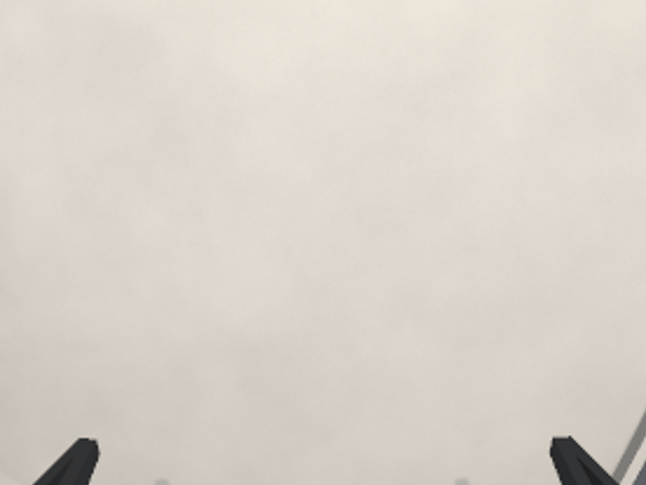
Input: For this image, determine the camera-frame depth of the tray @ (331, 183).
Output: 0.209 metres
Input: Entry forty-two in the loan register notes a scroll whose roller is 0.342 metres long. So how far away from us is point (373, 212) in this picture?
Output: 0.211 metres
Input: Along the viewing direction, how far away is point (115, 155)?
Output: 0.209 metres
